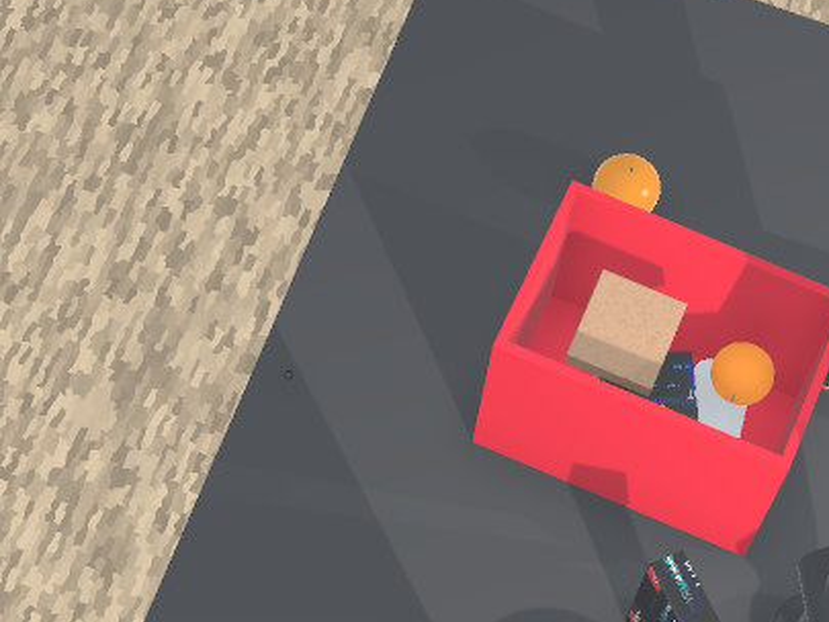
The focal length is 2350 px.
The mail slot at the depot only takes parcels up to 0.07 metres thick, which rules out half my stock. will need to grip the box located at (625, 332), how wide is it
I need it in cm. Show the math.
Depth: about 228.5 cm
Opposite edges: (585, 316), (666, 349)
Span in pixels = sqrt((666 - 585)^2 + (349 - 316)^2) = 87 px
True span = depth * span in pixels / focal length = 228.5 * 87 / 2350 = 8.5 cm
